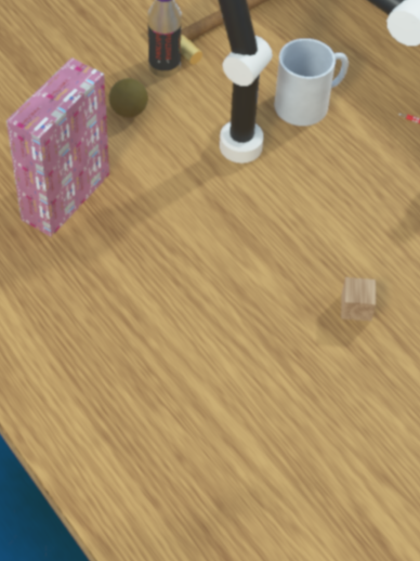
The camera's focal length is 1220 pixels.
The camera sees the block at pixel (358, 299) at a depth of 1.76 meters.
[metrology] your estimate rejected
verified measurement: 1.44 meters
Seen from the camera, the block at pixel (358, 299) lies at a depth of 1.44 meters.
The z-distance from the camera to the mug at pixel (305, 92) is 1.59 meters.
